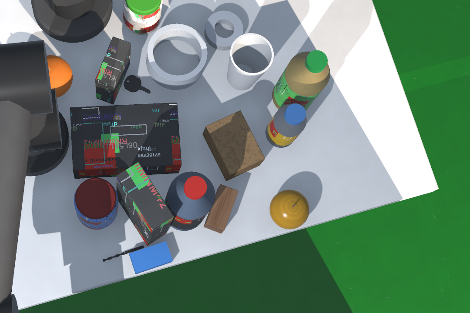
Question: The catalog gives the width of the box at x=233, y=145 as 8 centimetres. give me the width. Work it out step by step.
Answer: Physical size = 8.0 cm (your figure)
There's nothing to calculate: the width is 8.0 cm.
